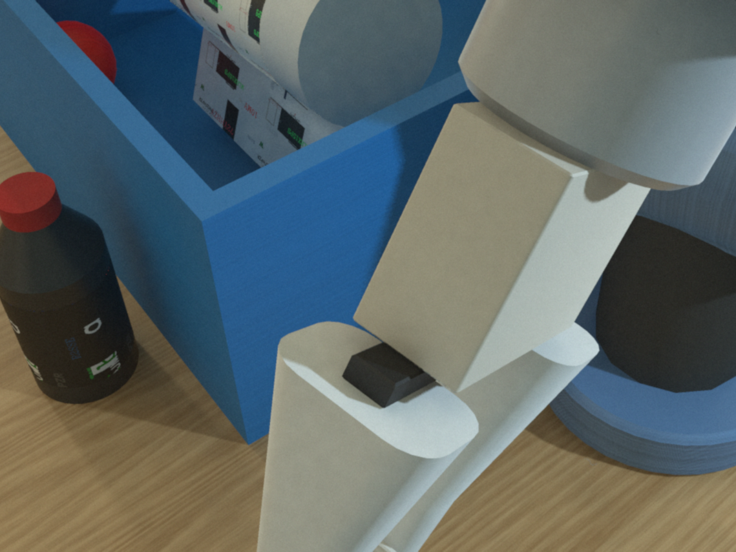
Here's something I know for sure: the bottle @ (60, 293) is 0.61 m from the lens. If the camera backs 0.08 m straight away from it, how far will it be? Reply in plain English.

That comes to 0.69 m.

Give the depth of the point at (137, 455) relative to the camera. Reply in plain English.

That's 0.655 m.

